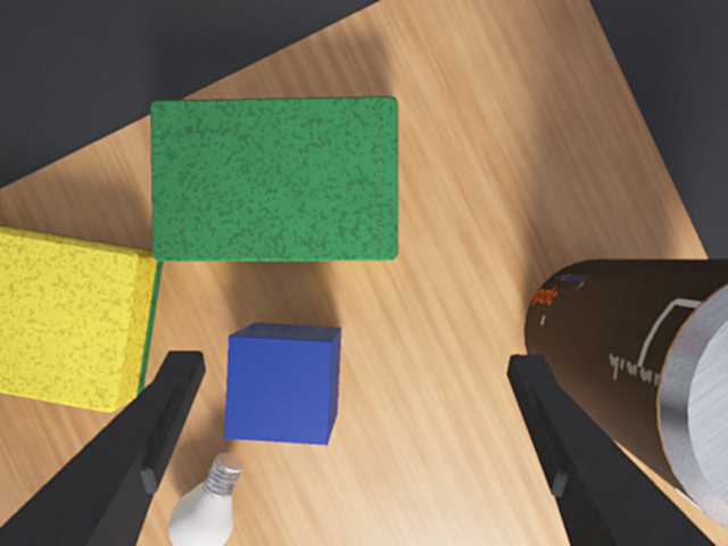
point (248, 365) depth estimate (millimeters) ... 196
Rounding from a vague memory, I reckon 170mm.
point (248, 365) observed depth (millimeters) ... 196
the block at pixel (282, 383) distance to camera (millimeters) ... 196
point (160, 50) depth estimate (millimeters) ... 237
